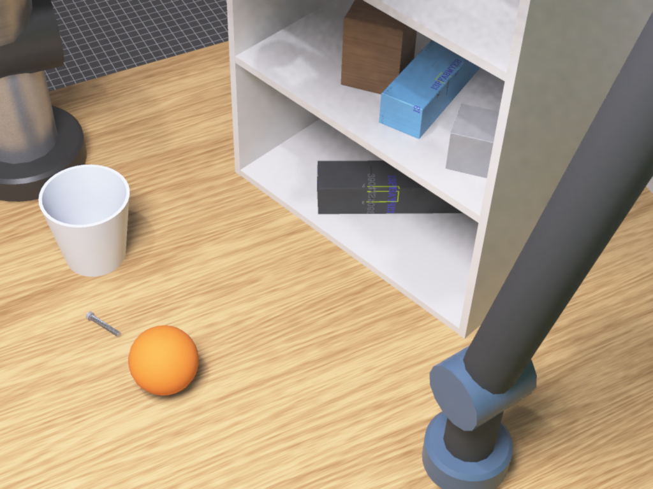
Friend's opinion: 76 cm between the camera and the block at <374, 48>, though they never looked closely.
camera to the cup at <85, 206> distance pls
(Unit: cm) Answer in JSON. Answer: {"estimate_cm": 115.8}
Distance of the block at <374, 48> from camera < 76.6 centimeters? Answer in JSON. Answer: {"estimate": false}
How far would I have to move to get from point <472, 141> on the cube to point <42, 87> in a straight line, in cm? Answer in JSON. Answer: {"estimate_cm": 48.4}
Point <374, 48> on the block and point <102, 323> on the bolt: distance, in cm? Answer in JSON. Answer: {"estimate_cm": 38.9}
